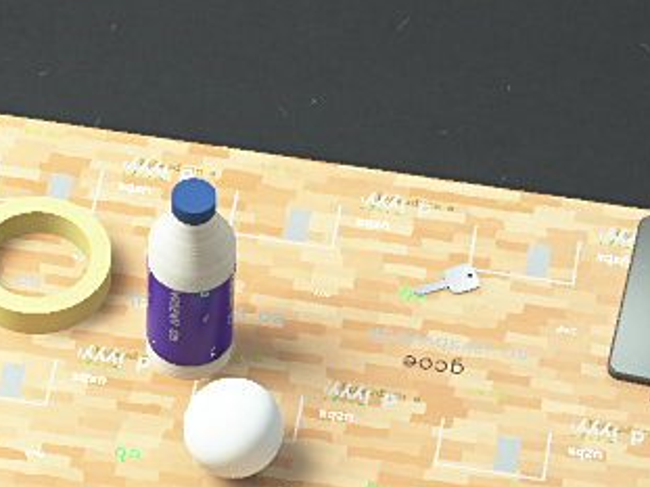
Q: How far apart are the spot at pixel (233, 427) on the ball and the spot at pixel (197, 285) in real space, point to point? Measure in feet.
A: 0.3
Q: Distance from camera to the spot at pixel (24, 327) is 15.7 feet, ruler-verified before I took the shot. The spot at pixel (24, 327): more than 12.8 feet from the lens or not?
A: yes
